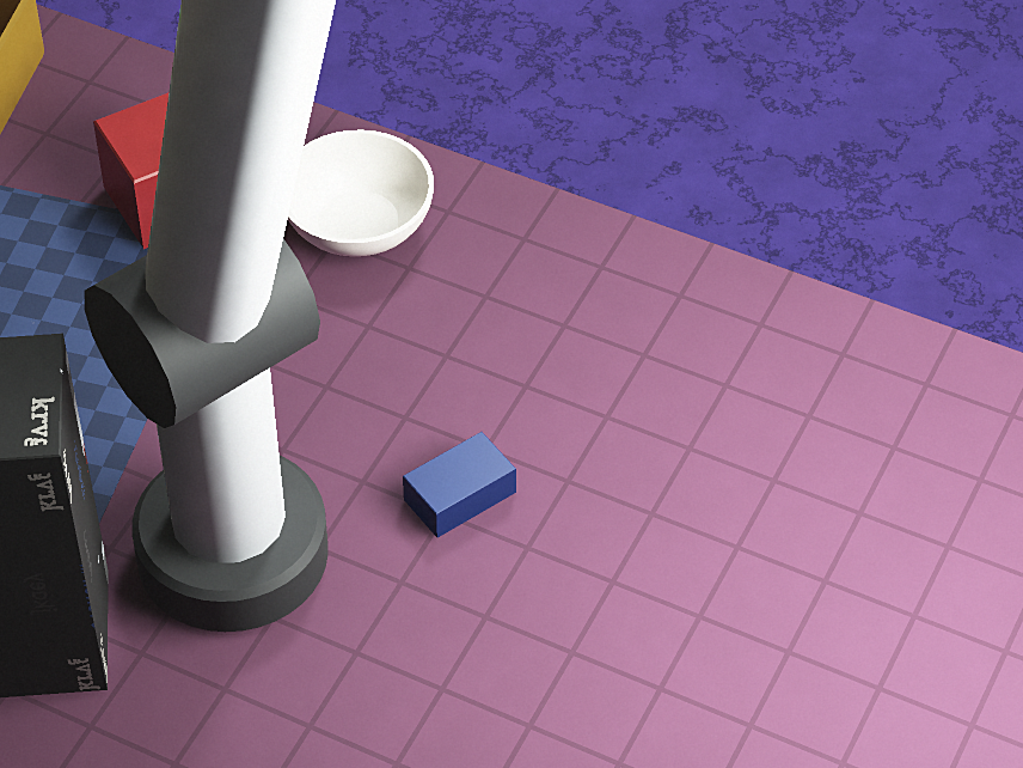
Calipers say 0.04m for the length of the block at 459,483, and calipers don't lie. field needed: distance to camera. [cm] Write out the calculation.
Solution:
True size = 4.0 cm (your figure)
Edges: (414, 510), (505, 457)
Size in pixels = √((505 - 414)² + (510 - 457)²) = 105 px
Focal length ≈ 2780 px
Depth = focal length · true size / size in pixels = 2780 · 4.0 / 105 = 105.9 cm
